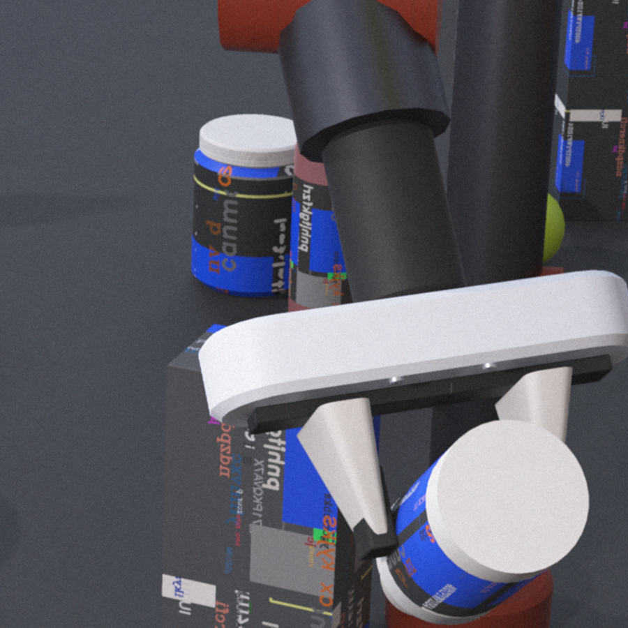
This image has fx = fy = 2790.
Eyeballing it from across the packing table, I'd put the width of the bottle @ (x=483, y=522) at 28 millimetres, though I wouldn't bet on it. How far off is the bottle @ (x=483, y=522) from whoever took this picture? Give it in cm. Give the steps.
Real size: about 5.0 cm
Edges: (433, 464), (525, 584)
Size in pixels = sqrt((525 - 433)^2 + (584 - 464)^2) = 151 px
Depth = focal length * real size / size in pixels = 2790 * 5.0 / 151 = 92.4 cm
